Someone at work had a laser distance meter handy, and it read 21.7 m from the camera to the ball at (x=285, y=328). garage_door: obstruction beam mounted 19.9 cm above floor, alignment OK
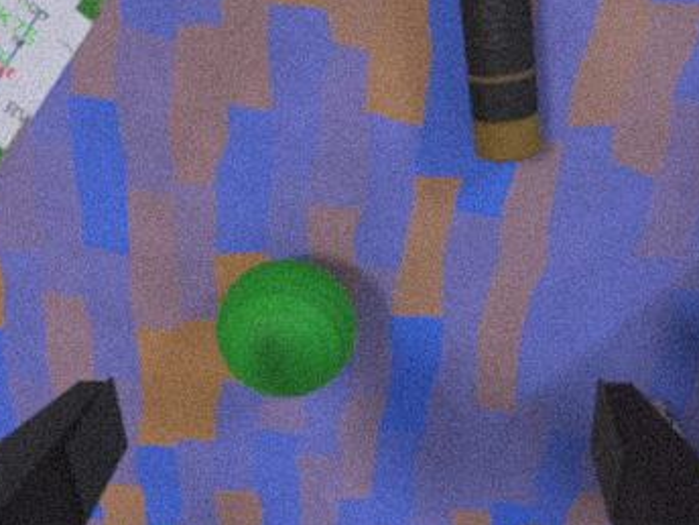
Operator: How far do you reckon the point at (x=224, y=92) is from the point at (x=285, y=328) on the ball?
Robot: 6.7 cm
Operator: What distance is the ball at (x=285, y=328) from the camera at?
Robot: 21.7 m can't be right. It looks like about 21.7 cm.
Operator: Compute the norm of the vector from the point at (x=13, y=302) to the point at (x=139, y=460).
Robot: 6.9 cm
